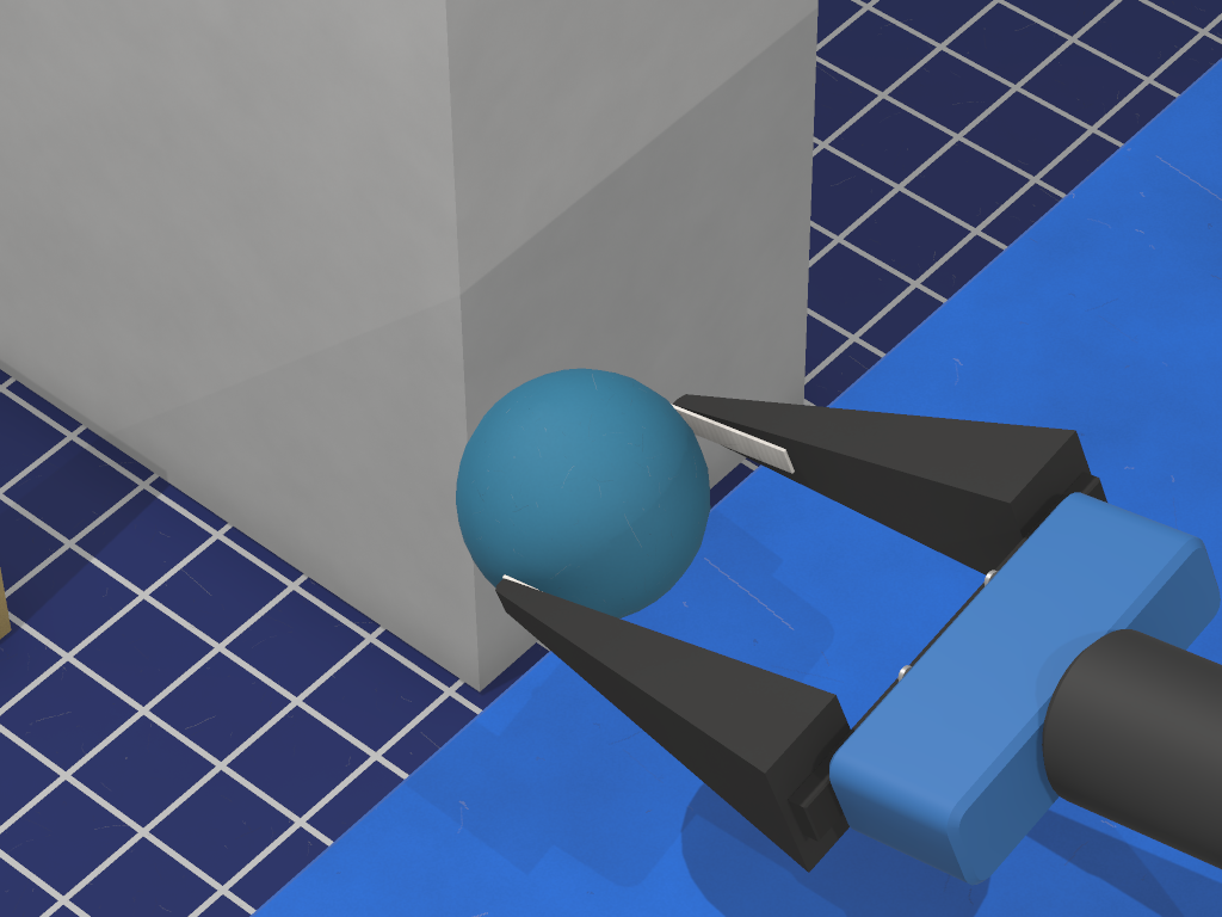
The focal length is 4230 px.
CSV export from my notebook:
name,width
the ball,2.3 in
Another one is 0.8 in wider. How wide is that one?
3.1 in
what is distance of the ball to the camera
approximately 37.7 in
